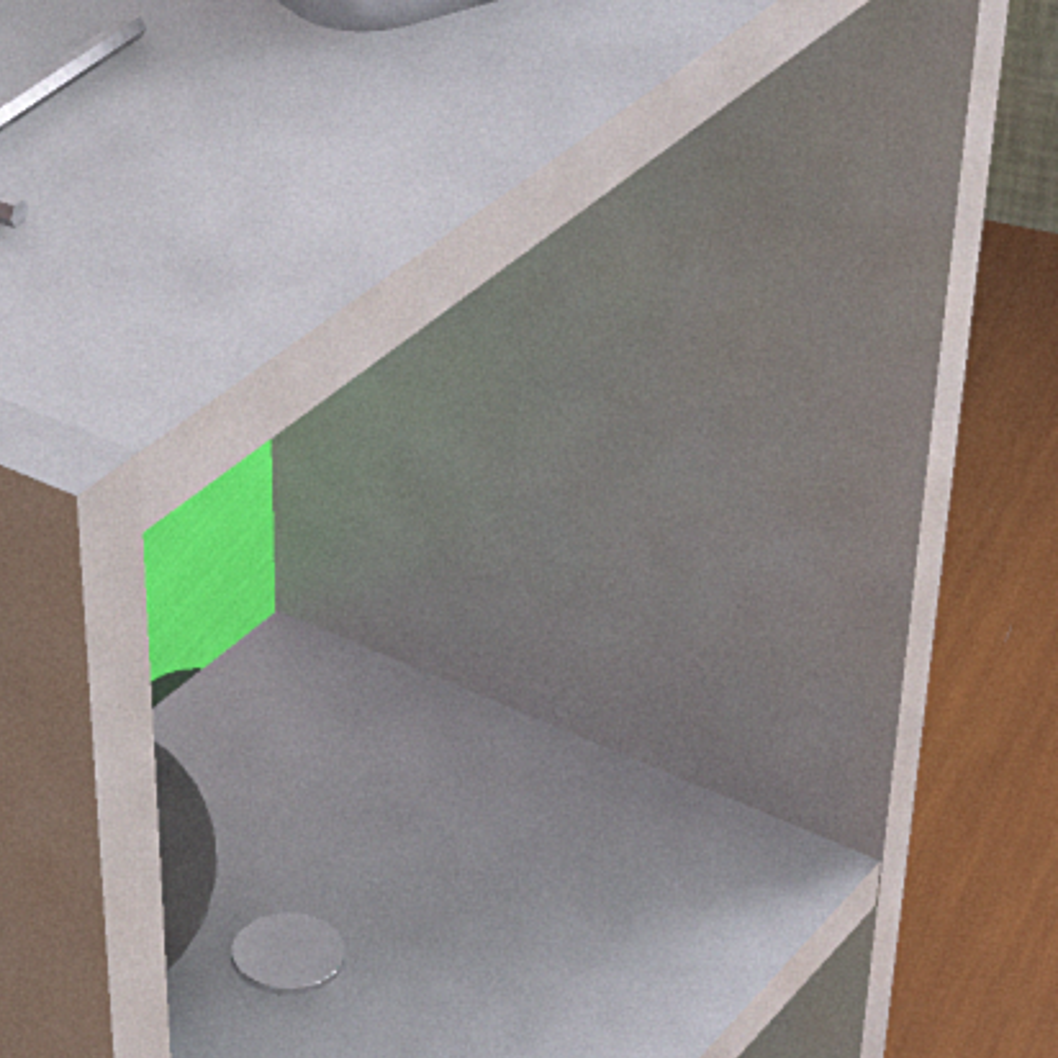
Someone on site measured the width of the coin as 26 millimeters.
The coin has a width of 26 millimeters.
